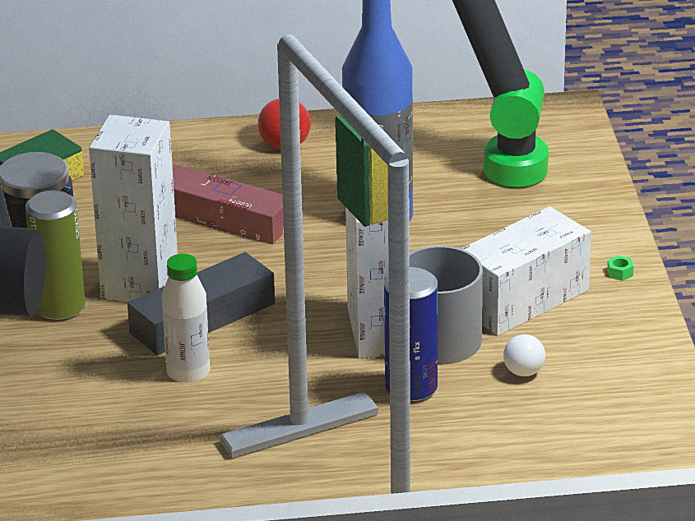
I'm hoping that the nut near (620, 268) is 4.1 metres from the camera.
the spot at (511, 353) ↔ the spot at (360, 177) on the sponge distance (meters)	0.4
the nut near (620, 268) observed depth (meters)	3
